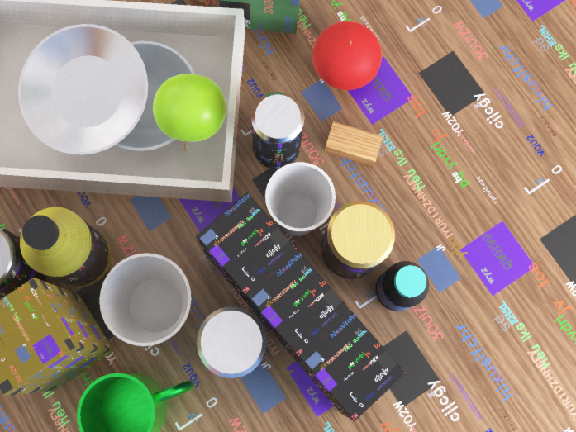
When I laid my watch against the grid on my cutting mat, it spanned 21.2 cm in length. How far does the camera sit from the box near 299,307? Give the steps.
Physical size ~ 21.7 cm
Endpoints: (218, 216), (378, 398)
Apparent size = sqrt((378 - 218)**2 + (398 - 216)**2) = 242 px
Focal length ~ 940 px
Depth = focal length * physical size / apparent size = 940 * 21.7 / 242 = 84.3 cm
